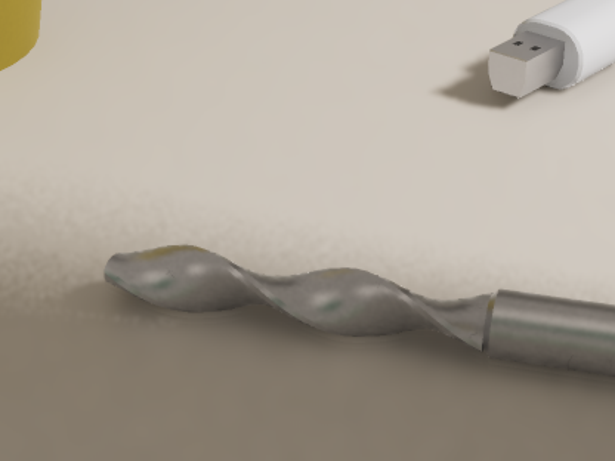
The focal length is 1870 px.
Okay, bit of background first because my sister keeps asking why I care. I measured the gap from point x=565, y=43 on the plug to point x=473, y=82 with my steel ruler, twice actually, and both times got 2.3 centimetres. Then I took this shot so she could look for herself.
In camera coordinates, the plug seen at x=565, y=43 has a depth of 41.7 centimetres.
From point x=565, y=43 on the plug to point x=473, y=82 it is 2.3 centimetres.
